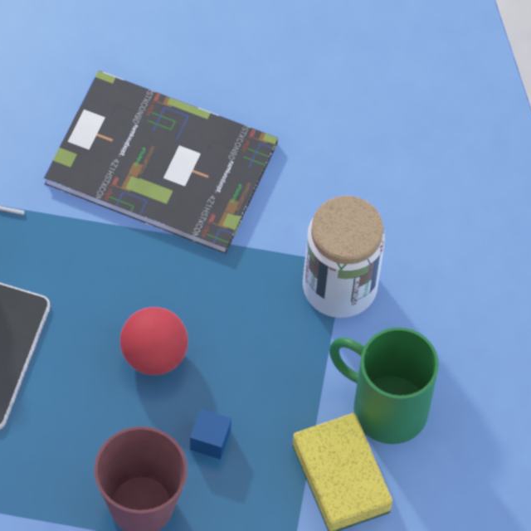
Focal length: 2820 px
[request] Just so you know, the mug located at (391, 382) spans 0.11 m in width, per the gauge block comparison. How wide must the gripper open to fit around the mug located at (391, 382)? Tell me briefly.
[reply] 0.11 m wide.
